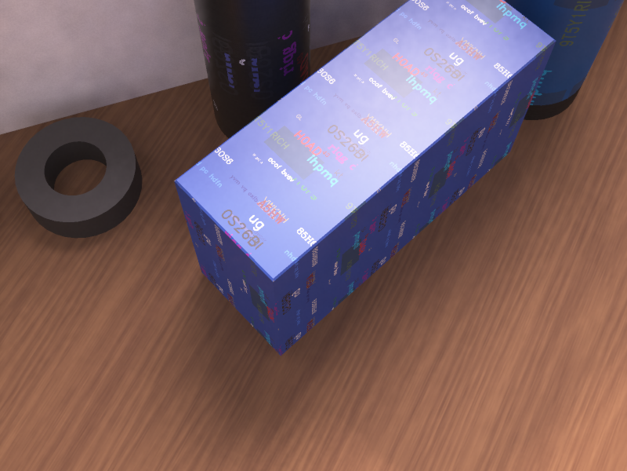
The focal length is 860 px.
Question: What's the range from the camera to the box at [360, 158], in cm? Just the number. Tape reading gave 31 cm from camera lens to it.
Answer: 31

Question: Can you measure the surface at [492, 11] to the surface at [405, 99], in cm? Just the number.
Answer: 5.5

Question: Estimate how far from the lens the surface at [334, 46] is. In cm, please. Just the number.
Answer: 43.7

